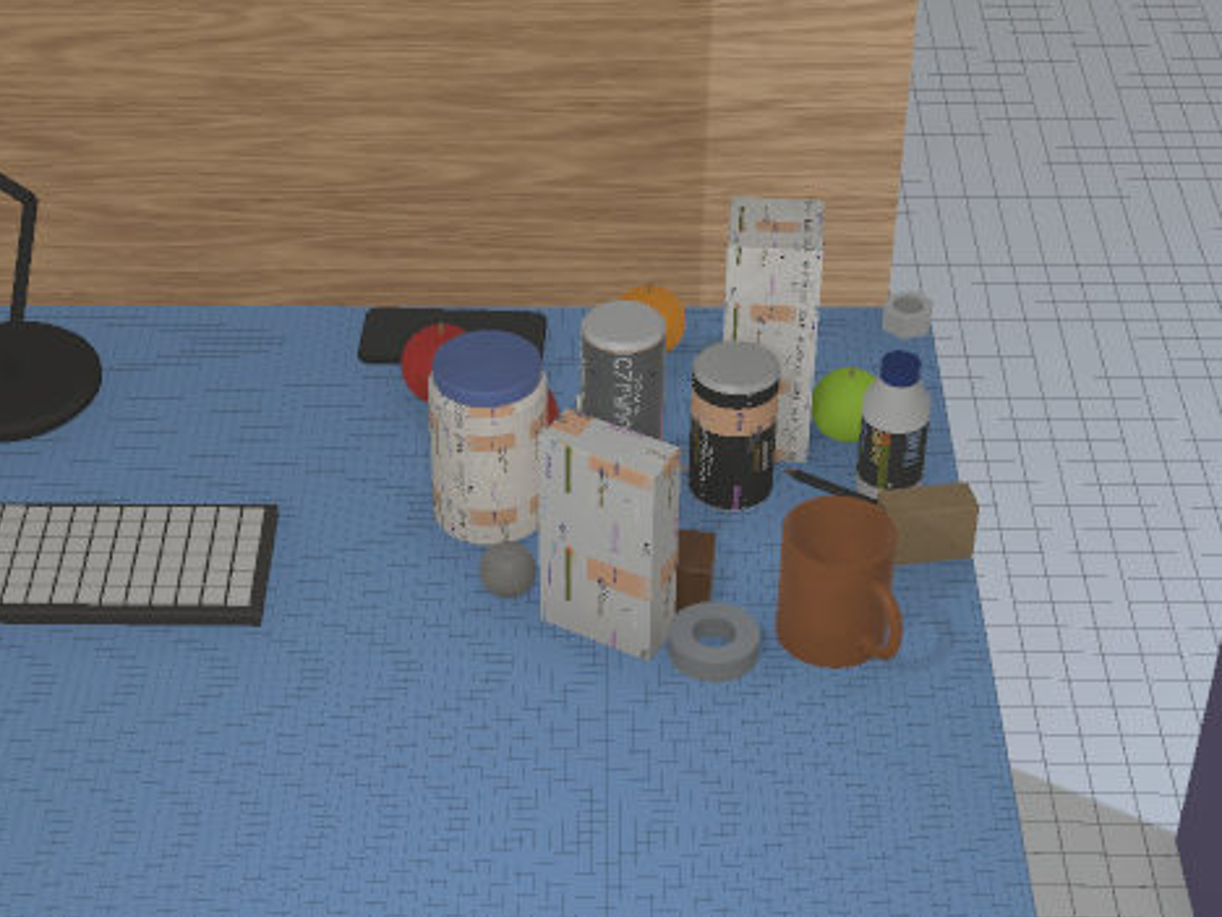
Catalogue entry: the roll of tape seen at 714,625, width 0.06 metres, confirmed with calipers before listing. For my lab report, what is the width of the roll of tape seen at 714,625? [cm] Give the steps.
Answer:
True size ~ 6.0 cm (given)
Answer: 6.0 cm
